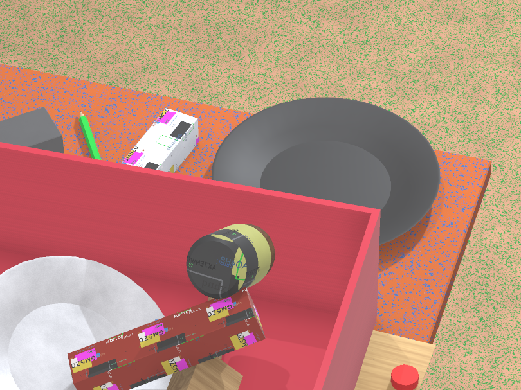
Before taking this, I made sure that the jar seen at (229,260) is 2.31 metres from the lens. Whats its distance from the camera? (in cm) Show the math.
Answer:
Depth ≈ 231.0 cm (your figure)
So the depth is 231.0 cm.
